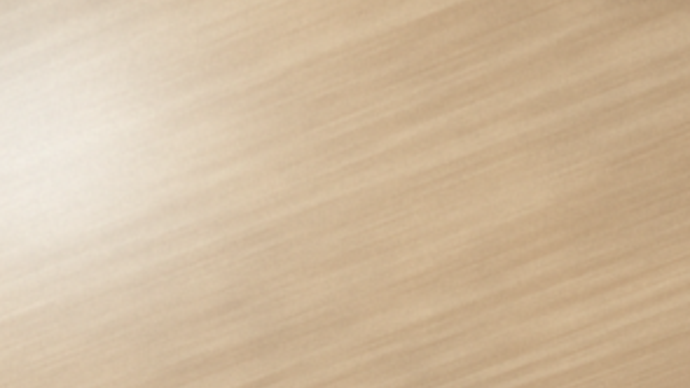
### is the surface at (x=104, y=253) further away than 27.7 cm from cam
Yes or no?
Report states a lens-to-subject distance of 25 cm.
no

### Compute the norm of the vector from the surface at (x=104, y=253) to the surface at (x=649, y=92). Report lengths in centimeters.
I get 11.4 cm.

